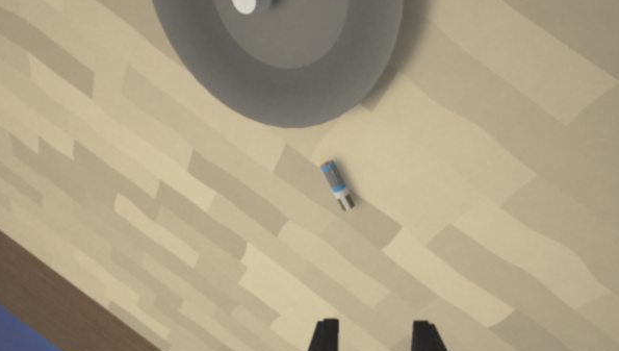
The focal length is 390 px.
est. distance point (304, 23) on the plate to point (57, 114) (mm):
387
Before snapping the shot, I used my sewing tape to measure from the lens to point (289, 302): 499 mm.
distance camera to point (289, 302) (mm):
499
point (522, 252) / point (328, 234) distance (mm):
188
